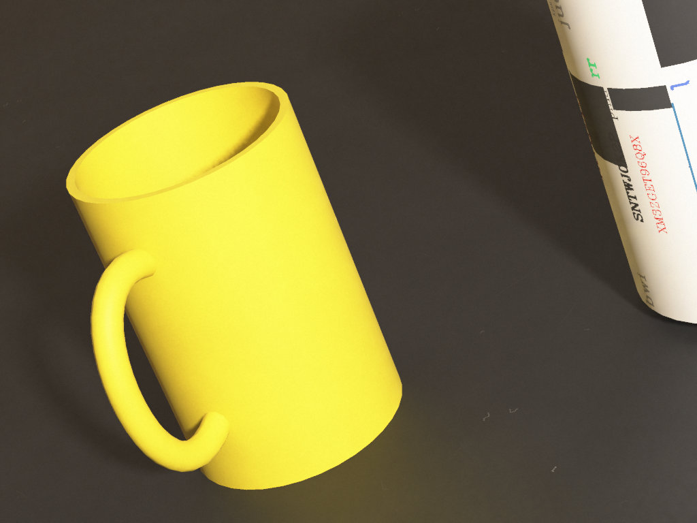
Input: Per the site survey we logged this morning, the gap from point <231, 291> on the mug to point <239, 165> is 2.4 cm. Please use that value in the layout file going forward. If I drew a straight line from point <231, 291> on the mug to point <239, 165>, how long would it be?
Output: 2.4 cm.
